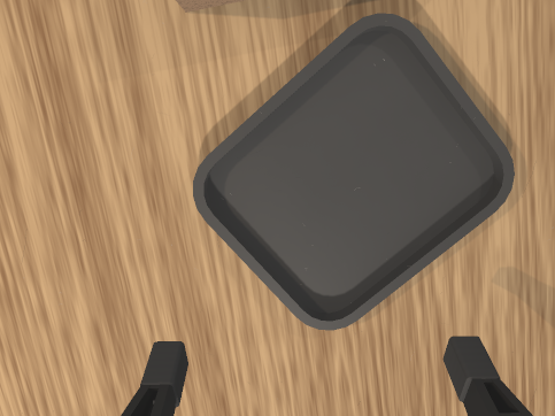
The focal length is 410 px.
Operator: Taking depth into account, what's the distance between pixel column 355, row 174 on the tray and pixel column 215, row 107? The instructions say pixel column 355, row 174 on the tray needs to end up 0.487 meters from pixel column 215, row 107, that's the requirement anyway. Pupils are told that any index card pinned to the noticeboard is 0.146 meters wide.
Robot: Around 0.115 meters
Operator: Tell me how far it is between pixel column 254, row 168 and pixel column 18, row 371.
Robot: Around 0.264 meters
